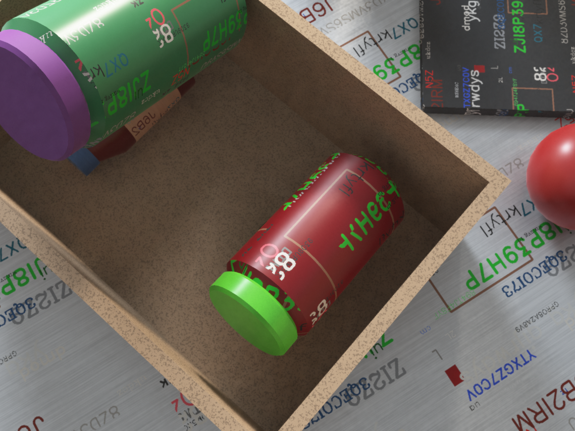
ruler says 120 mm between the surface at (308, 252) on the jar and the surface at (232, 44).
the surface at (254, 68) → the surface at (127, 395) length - 217 mm
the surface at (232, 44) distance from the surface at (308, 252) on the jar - 120 mm
